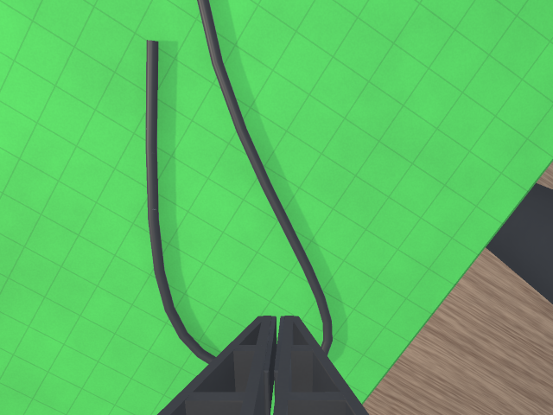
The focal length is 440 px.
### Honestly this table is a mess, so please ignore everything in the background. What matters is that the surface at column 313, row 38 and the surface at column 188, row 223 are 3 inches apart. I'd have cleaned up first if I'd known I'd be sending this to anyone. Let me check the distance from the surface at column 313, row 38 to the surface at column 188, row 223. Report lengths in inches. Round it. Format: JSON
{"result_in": 3}

